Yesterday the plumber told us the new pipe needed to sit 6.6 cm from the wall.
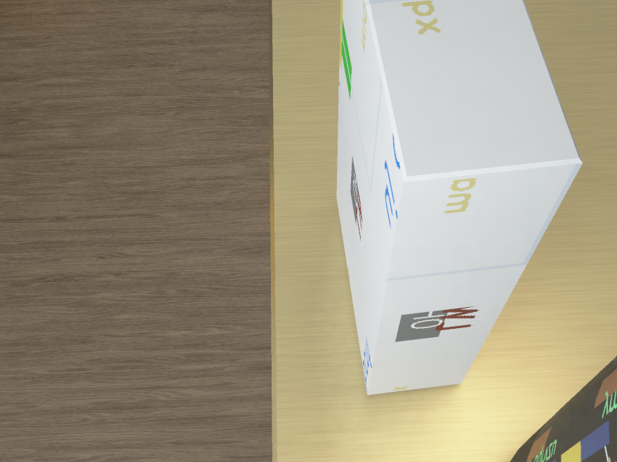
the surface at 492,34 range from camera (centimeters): 16.5
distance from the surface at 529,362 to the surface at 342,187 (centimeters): 10.3
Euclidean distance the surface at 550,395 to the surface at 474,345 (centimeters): 6
